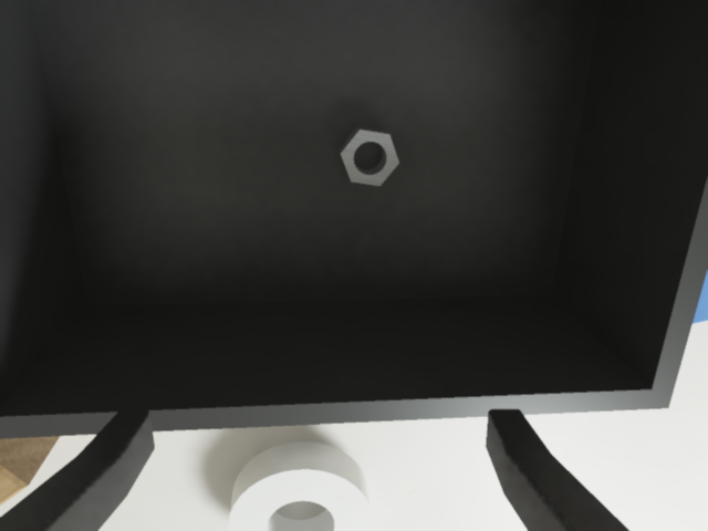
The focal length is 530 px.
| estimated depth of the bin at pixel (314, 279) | 22.1 centimeters |
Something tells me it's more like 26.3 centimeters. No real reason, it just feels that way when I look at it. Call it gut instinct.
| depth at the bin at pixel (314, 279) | 22.1 centimeters |
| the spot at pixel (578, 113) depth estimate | 20.6 centimeters |
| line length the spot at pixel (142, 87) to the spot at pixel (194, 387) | 10.8 centimeters |
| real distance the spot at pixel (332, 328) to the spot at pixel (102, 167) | 10.5 centimeters |
